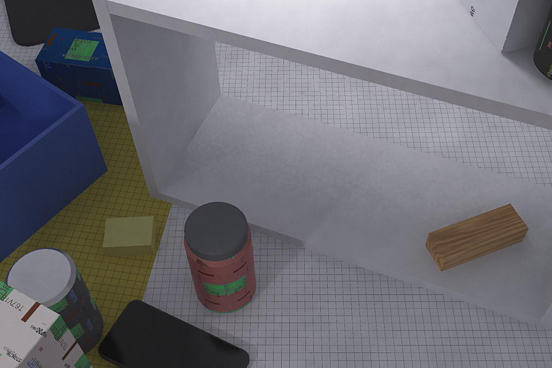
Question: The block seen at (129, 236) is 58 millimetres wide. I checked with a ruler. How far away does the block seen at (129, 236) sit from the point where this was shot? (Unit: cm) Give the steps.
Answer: Actual size ≈ 5.8 cm (as stated)
Opposite edges: (104, 237), (155, 235)
Size in pixels = √((155 − 104)² + (237 − 235)²) = 51 px
Focal length ≈ 680 px
Distance from the camera = focal length × actual size / size in pixels = 680 × 5.8 / 51 = 77.3 cm
